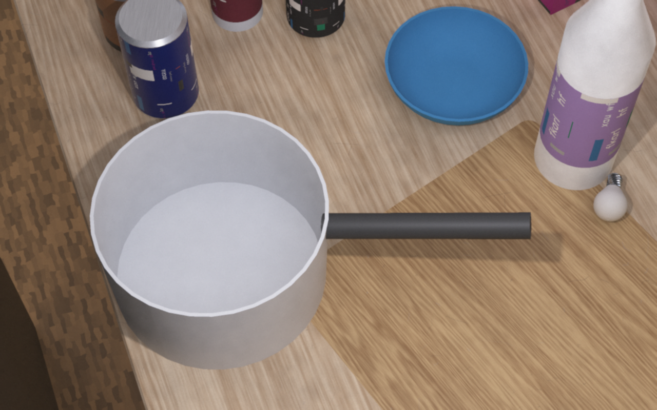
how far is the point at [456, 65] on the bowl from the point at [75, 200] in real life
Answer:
108.8 centimeters or so.
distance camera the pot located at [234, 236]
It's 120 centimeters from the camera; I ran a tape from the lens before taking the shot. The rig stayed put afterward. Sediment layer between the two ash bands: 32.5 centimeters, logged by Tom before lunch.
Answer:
You said it's 120 centimeters.
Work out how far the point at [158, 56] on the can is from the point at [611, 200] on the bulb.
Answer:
It comes to 45.3 centimeters.
